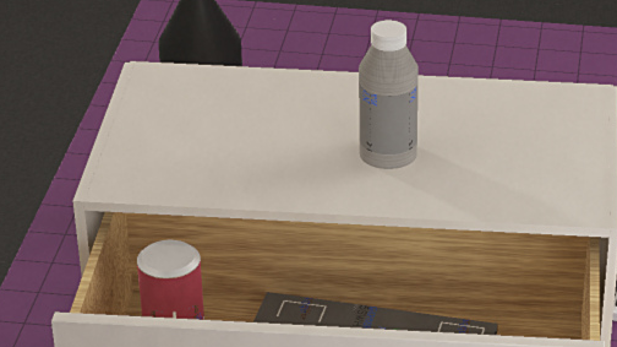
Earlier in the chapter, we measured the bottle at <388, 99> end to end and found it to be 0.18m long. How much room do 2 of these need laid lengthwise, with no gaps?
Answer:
0.36m
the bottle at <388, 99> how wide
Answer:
approx. 0.07m
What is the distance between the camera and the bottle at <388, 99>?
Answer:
approx. 2.31m
